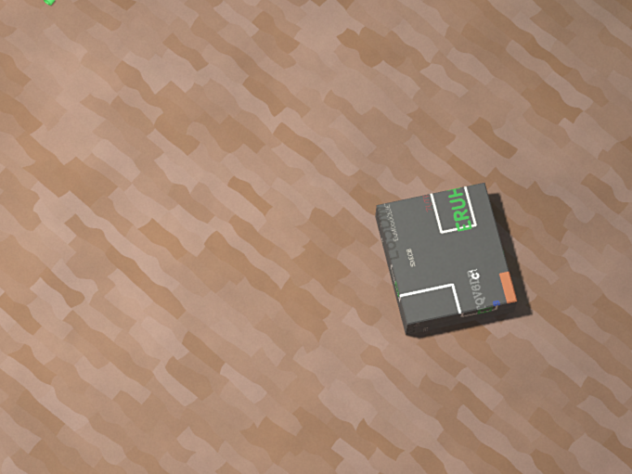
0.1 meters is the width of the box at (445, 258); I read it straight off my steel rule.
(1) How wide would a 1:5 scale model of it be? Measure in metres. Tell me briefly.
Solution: Going by the figure you gave, it's 0.02 meters.
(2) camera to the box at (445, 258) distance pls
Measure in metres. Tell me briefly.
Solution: Depth: 2.83 meters.
